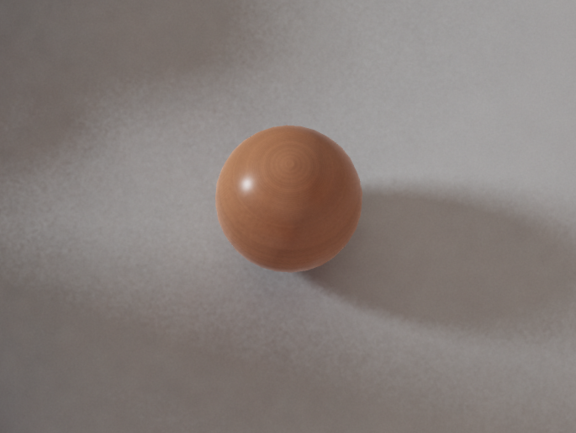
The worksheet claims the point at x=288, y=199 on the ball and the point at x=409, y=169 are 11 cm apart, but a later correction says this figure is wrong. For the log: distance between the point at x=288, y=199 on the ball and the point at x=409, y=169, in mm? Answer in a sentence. The direct distance between the point at x=288, y=199 on the ball and the point at x=409, y=169 works out to 84mm.
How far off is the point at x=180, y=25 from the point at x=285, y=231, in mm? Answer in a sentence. The Euclidean distance from the point at x=285, y=231 to the point at x=180, y=25 measures 136mm.
